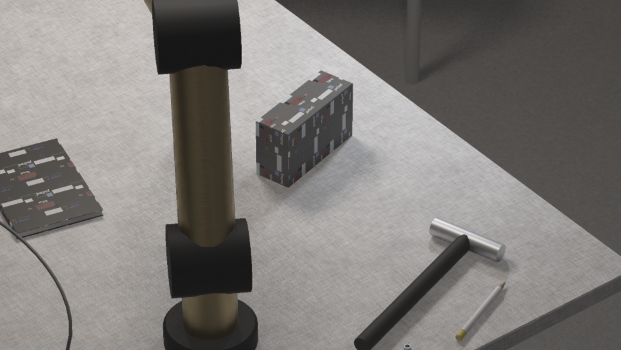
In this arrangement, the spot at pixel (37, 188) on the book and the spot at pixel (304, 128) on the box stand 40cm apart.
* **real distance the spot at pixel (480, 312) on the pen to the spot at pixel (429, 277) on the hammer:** 9cm
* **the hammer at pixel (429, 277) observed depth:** 349cm
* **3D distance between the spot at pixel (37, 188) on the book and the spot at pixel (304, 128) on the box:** 40cm
